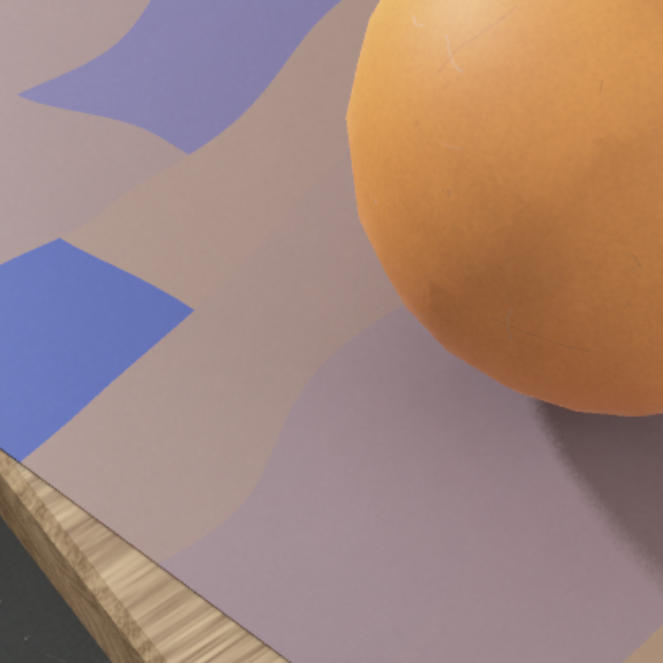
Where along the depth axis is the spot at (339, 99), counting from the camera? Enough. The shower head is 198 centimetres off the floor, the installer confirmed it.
About 34.5 centimetres from the camera.
